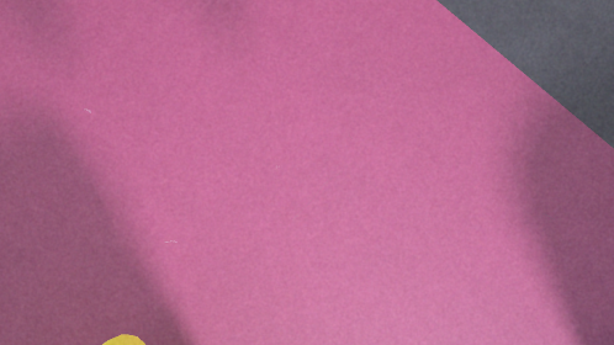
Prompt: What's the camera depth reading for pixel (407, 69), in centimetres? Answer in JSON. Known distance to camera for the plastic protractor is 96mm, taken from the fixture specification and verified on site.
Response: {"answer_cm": 21}

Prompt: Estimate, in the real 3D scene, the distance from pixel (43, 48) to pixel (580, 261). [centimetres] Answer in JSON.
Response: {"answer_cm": 24}

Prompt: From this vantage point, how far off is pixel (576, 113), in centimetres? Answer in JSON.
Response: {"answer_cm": 21.4}

